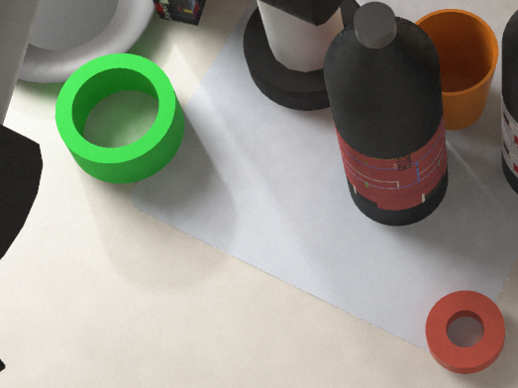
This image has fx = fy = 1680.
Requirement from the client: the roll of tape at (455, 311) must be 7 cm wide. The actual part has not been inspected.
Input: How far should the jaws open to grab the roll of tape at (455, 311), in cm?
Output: 6 cm
